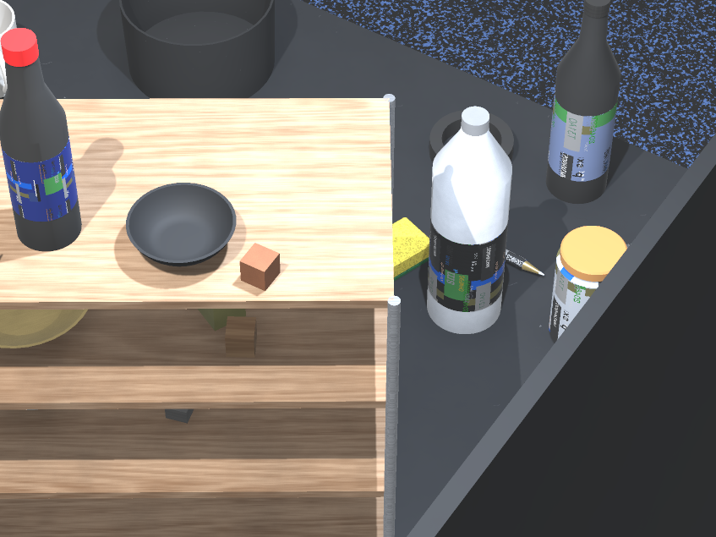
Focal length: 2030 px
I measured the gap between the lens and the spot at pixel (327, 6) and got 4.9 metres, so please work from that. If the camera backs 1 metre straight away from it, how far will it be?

5.9 metres.

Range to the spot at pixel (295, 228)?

2.19 metres.

